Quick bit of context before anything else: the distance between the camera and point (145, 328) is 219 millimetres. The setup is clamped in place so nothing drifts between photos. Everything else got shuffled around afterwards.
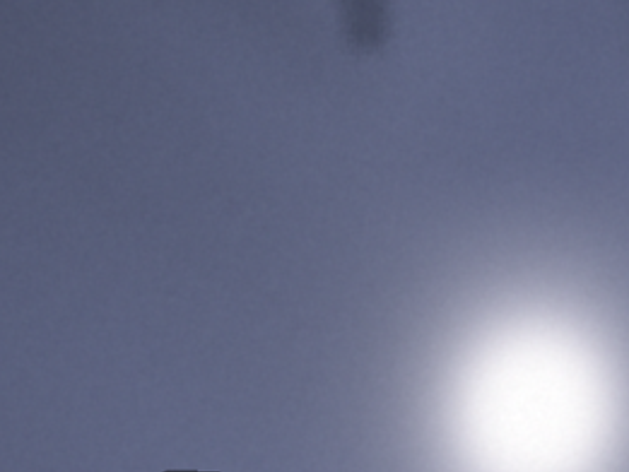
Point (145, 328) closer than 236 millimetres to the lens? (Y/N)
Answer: Y
